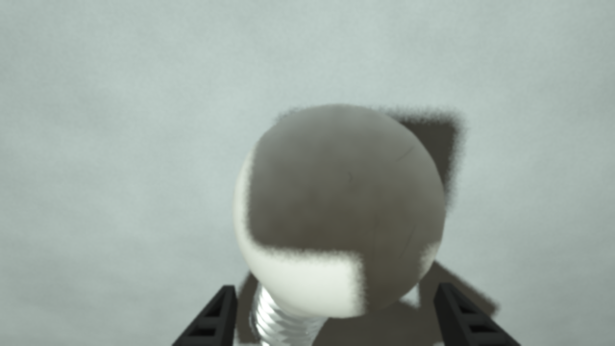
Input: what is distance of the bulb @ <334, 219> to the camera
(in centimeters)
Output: 6.8 cm.
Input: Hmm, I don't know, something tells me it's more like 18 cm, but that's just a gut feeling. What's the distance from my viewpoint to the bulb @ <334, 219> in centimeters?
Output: 6.8 cm.
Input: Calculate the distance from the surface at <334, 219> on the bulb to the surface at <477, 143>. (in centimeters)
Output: 7 cm.
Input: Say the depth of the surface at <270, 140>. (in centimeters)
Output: 8.1 cm.
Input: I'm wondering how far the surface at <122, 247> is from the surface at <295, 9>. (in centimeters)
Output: 11.5 cm.
